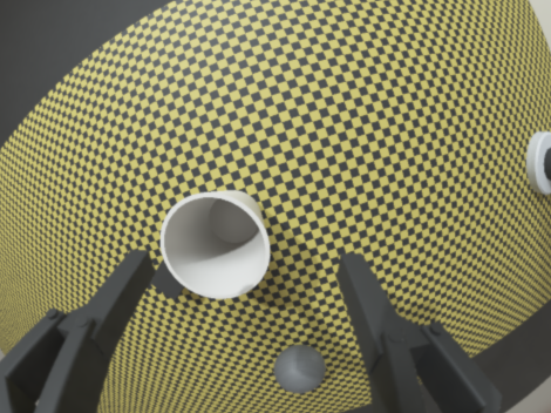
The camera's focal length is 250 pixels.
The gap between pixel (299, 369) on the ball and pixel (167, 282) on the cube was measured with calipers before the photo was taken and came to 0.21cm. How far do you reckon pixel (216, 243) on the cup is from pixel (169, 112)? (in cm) 14.1cm
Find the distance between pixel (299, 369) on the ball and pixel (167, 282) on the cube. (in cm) Roughly 16.7cm. The 0.21cm figure must have the wrong number or unit.
